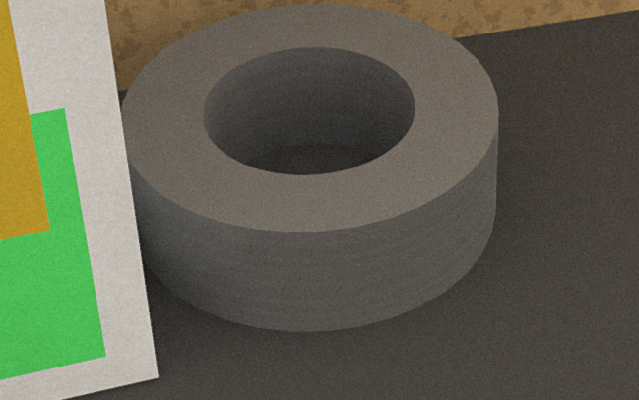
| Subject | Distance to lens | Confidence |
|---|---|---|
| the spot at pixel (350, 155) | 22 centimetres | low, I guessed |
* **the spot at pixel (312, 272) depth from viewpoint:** 24.1 centimetres.
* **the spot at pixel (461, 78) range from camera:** 26.3 centimetres.
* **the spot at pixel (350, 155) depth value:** 28 centimetres.
